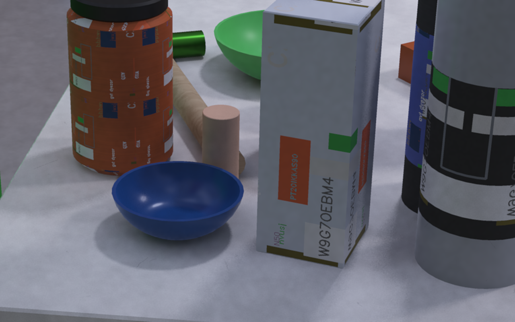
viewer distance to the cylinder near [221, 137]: 982 mm
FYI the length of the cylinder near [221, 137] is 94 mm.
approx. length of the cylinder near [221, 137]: 94 mm
